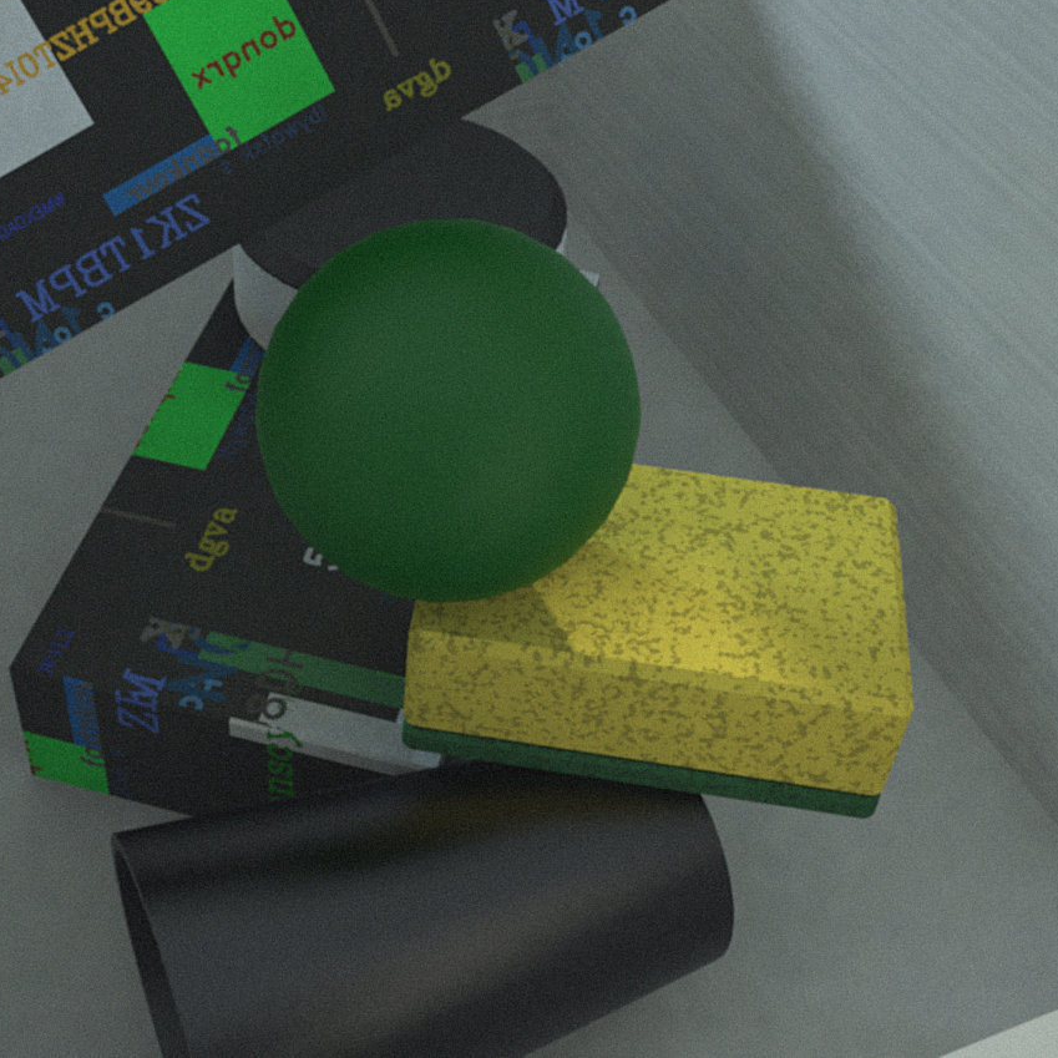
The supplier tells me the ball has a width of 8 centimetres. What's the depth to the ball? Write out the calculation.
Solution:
True size: about 8.0 cm (your figure)
Edge pixels: (266, 470), (629, 349)
Size in pixels = sqrt((629 - 266)^2 + (470 - 349)^2) = 383 px
Focal length: about 1670 px
Depth = focal length * true size / size in pixels = 1670 * 8.0 / 383 = 34.9 cm
